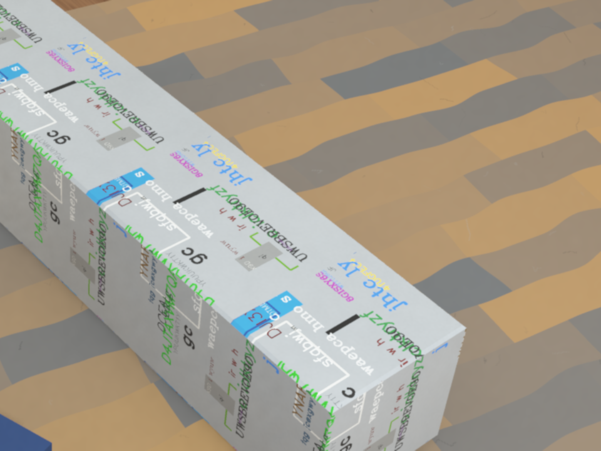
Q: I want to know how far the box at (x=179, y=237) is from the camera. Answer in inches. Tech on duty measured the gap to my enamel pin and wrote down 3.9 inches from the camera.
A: About 13.1 inches
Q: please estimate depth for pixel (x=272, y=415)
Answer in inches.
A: About 12.4 inches
